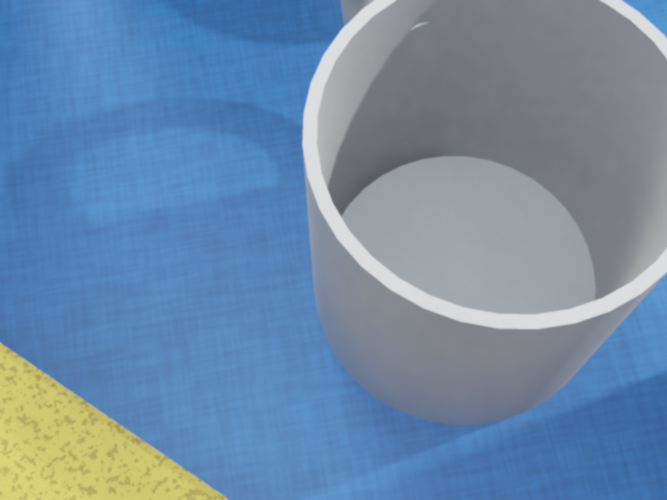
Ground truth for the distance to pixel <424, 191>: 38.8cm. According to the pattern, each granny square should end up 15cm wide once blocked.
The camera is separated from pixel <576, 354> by 28.9cm.
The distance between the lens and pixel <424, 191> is 38.8cm.
